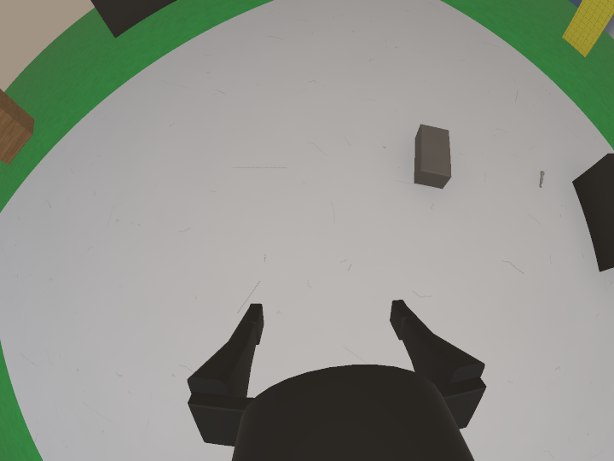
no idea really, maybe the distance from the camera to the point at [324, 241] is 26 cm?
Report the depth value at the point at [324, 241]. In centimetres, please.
19.8 cm
